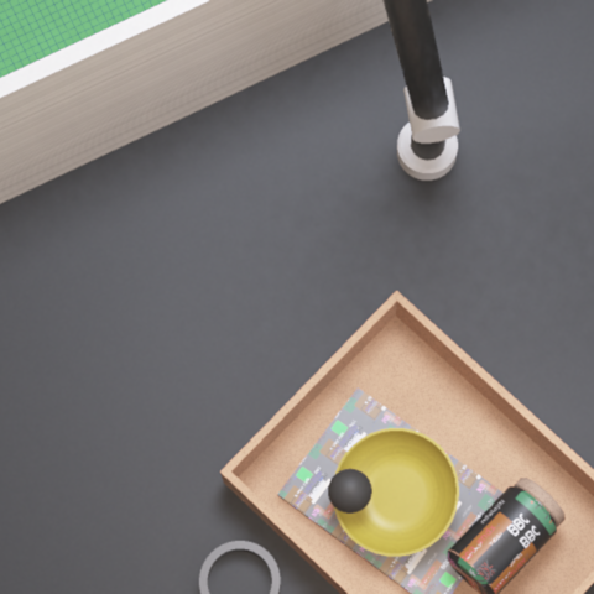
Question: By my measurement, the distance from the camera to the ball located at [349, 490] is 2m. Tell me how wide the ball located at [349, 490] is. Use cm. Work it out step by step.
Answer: Depth ≈ 200.0 cm (your figure)
Endpoints: (328, 491), (371, 491)
Apparent size = 371 - 328 = 43 px
Focal length ≈ 2150 px
Real size = depth * apparent size / focal length = 200.0 * 43 / 2150 = 4.0 cm
